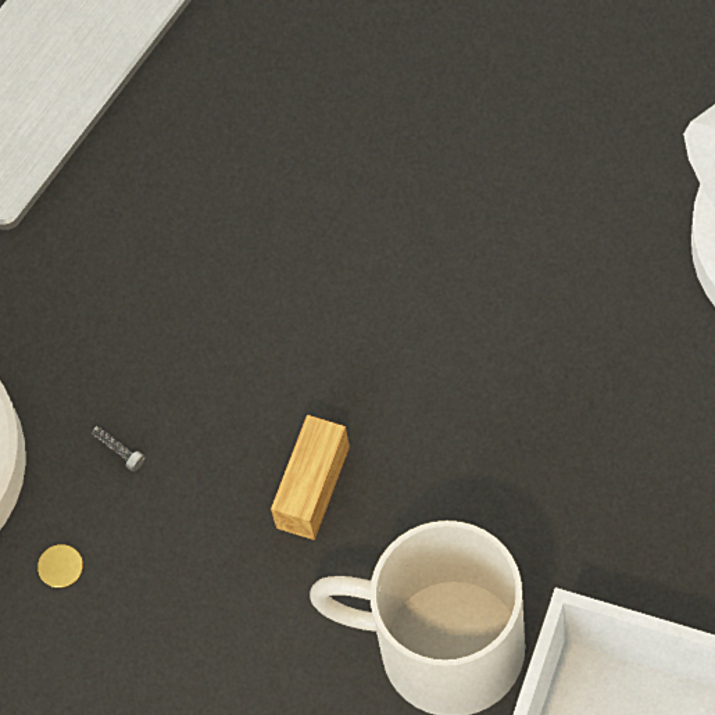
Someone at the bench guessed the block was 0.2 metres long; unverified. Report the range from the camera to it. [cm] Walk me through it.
Physical span ≈ 6.4 cm
Opposite edges: (290, 530), (331, 422)
Span in pixels = √((331 − 290)² + (530 − 422)²) = 116 px
Focal length ≈ 3110 px
Distance from the camera = focal length × physical span / span in pixels = 3110 × 6.4 / 116 = 171.6 cm
